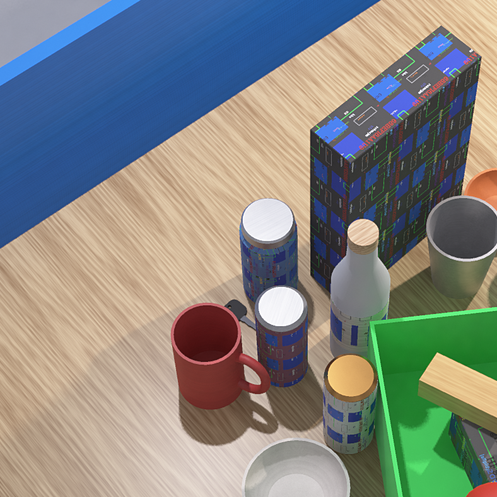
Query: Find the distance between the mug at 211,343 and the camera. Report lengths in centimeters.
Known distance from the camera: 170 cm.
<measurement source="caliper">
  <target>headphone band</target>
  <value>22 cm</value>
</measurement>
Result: 170 cm
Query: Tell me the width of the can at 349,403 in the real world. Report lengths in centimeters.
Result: 5 cm
